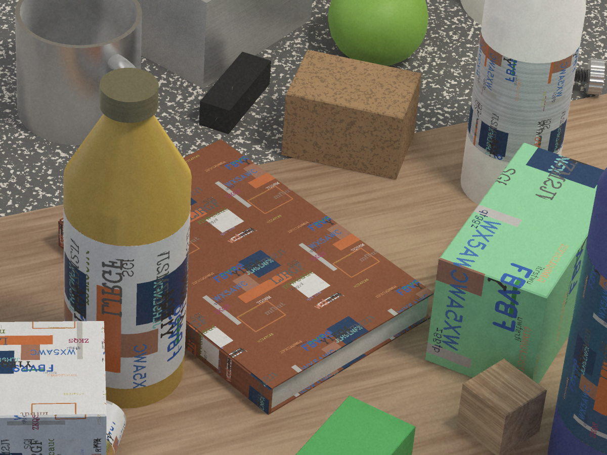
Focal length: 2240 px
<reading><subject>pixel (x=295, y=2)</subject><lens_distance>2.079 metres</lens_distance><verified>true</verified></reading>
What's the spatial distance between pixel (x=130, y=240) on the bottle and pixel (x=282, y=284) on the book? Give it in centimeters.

I get 21.7 centimeters.

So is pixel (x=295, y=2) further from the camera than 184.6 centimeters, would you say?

Yes

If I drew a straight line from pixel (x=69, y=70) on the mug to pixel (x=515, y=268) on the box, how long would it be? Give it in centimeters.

I get 44.5 centimeters.

